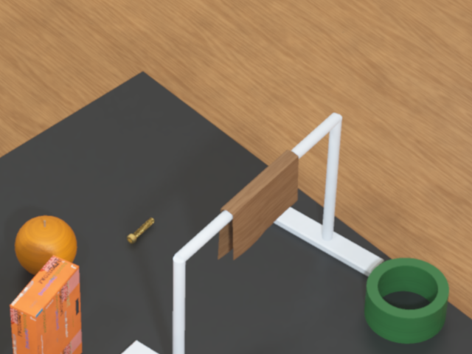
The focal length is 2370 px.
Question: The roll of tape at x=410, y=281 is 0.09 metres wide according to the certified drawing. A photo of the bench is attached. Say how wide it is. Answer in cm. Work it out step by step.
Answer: Physical span = 9.0 cm, as given
Answer: 9.0 cm
